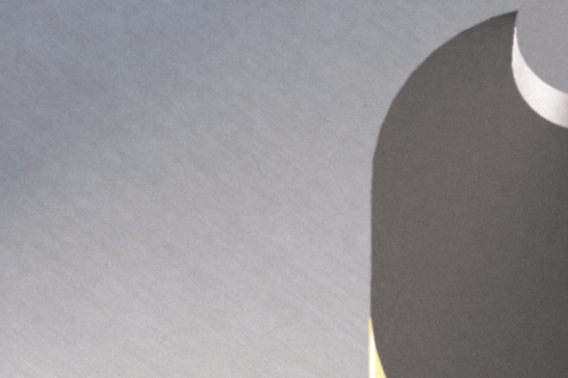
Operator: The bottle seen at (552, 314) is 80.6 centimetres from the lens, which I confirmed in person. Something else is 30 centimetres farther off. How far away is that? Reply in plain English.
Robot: It works out to 110.6 centimetres.
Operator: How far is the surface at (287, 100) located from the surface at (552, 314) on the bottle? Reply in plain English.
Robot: Straight line: 30.1 centimetres.
